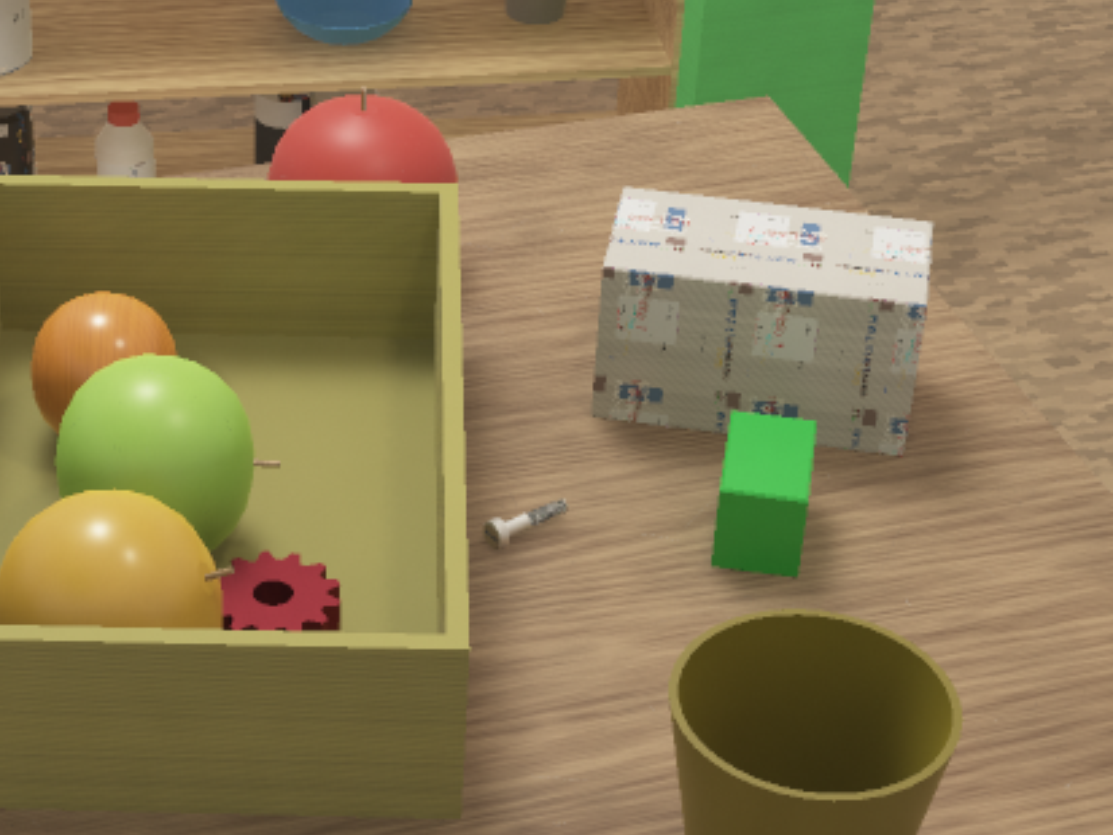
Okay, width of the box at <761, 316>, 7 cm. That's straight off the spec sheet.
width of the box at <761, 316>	7 cm
